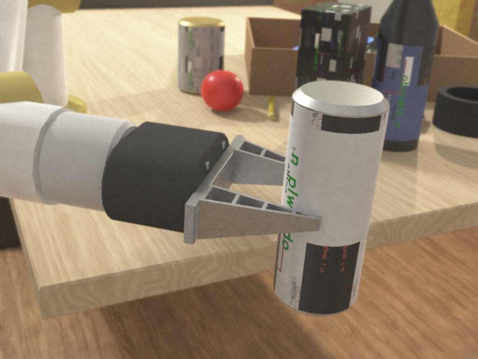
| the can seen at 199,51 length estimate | 12 cm |
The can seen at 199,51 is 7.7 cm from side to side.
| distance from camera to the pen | 94.1 cm |
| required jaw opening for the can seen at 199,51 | 7.7 cm |
